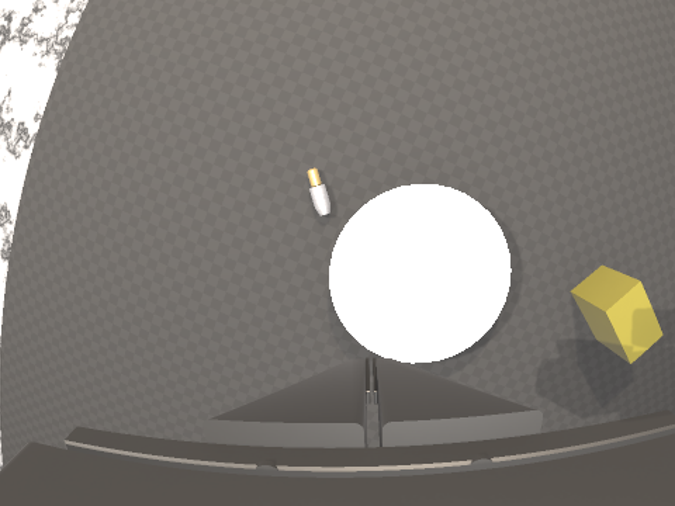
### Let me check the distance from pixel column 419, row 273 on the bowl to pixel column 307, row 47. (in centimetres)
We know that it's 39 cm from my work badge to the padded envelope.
Close to 20.4 cm.

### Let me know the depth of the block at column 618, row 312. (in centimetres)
Approximately 29.2 cm.

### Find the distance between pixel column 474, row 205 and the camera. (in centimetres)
The depth is 31.4 cm.

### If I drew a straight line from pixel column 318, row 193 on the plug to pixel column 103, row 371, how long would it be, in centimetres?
Roughly 27.4 cm.

